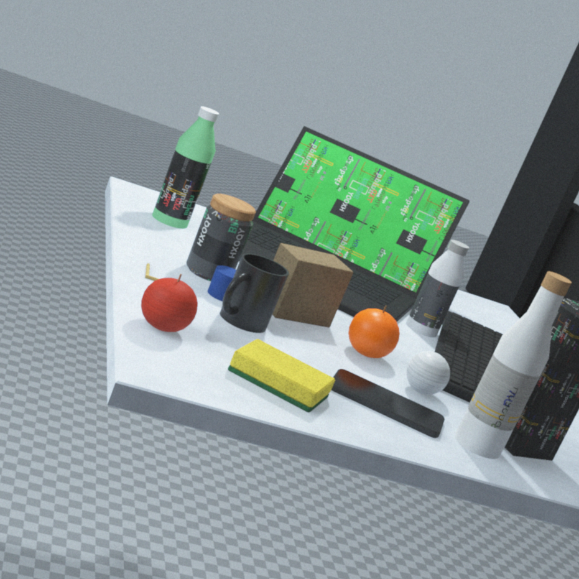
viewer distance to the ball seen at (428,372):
1.4 m
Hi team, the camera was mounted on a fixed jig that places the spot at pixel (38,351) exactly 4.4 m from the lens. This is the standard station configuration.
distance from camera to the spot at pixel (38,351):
4.4 m
